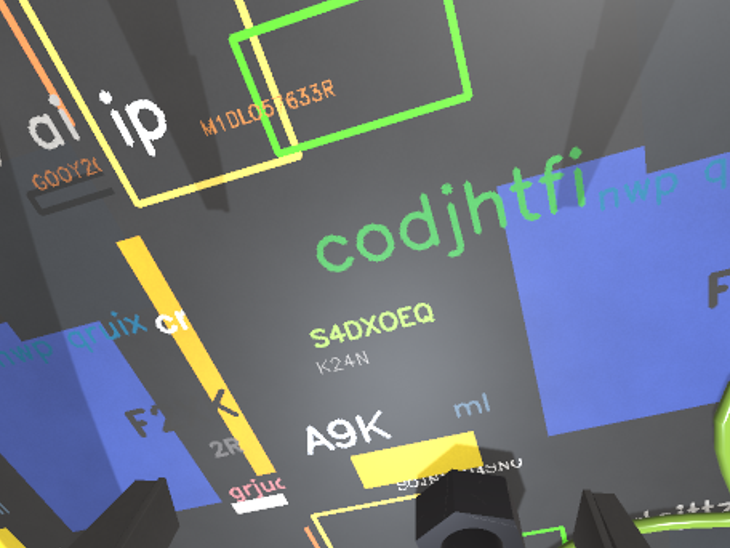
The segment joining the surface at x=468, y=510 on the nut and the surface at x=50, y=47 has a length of 0.191 metres.
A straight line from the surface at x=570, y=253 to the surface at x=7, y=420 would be 0.216 metres long.
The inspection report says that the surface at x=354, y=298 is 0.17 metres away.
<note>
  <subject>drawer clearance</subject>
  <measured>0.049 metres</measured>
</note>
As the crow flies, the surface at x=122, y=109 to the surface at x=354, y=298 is 0.088 metres.
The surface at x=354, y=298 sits 0.17 metres from the camera.
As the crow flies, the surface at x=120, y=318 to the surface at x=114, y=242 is 0.029 metres.
